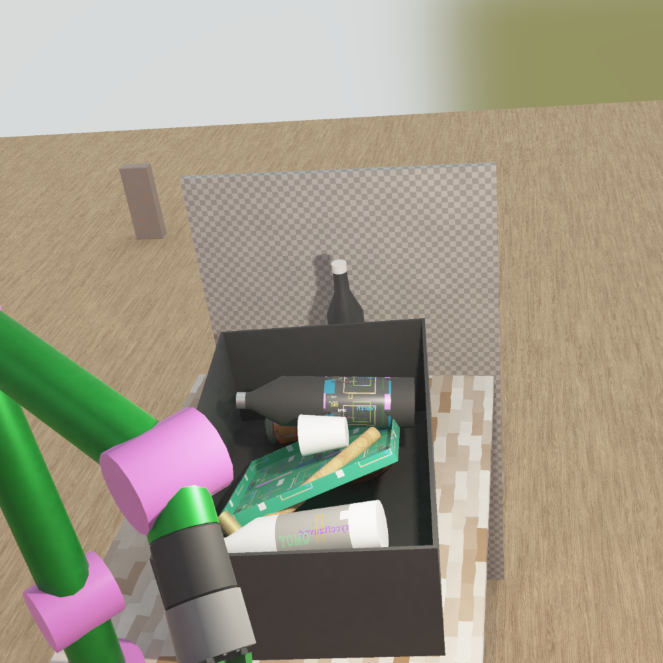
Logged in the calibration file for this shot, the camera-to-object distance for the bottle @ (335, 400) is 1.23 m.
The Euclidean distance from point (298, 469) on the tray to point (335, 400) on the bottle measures 0.12 m.
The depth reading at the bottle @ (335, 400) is 1.23 m.
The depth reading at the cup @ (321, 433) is 1.18 m.
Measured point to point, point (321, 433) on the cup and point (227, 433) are 0.26 m apart.
